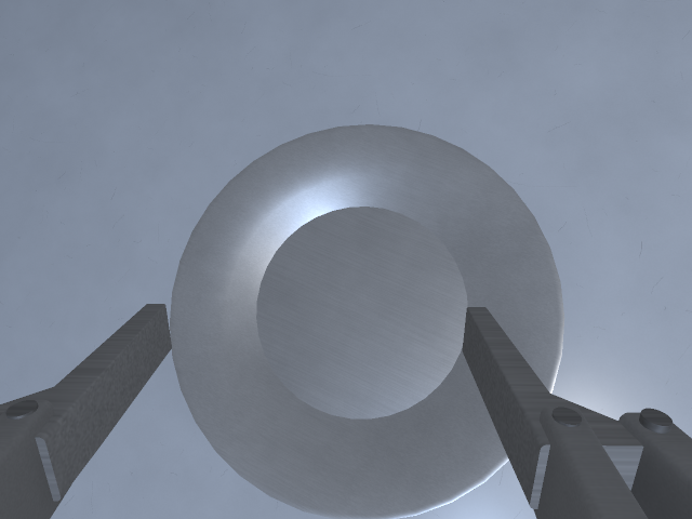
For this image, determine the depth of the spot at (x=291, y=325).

26.9 centimetres

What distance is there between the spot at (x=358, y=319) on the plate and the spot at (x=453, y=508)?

11.3 centimetres

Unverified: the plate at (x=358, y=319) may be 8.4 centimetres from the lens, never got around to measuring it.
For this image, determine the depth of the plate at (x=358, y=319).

26.5 centimetres

